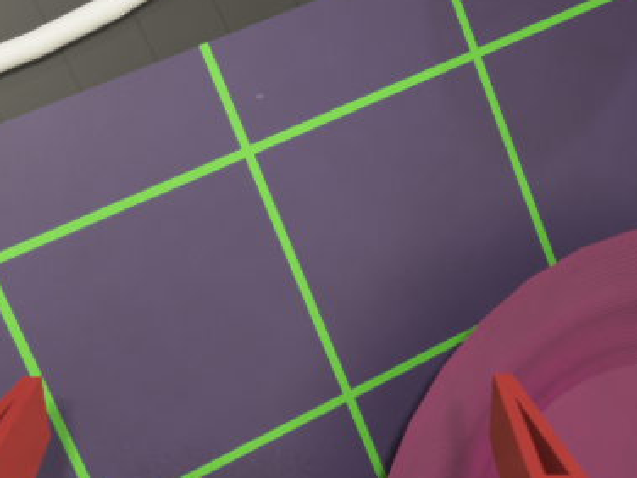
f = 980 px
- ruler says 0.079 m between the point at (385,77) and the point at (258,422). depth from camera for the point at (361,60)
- 0.21 m
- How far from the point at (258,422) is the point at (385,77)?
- 0.079 m
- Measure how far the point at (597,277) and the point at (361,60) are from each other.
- 0.069 m
